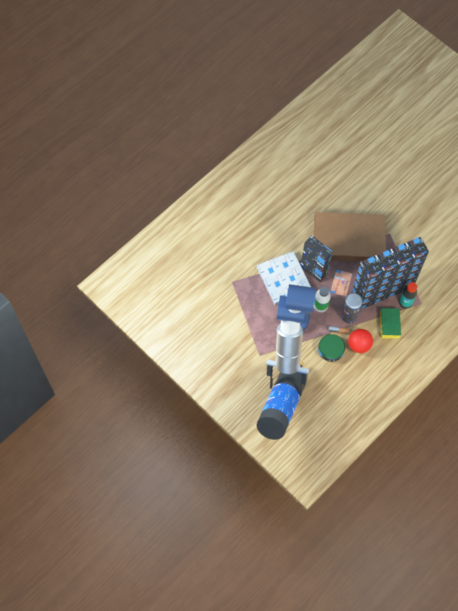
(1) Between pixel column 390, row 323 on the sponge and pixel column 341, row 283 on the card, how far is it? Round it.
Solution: Estimated: 22 centimeters.
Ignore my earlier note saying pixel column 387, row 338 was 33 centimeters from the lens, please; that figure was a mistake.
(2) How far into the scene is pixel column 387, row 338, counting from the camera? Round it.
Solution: Close to 326 centimeters.
